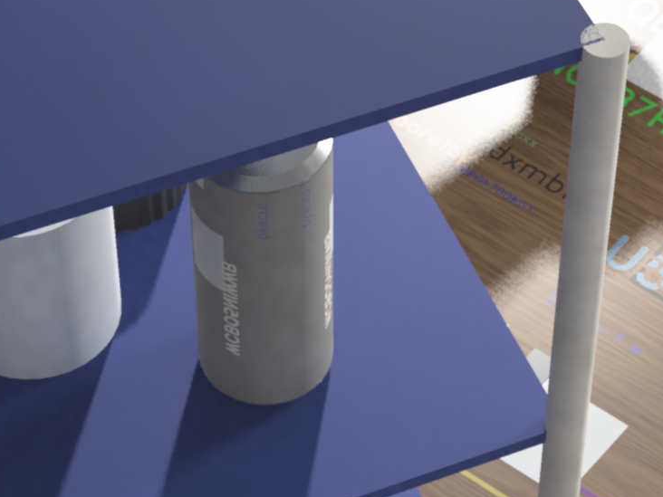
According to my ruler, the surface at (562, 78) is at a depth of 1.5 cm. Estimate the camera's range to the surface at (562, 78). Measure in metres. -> I think there's been a mix-up: it looks like 1.531 m, not 1.5 cm.
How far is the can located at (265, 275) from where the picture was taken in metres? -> 1.047 m
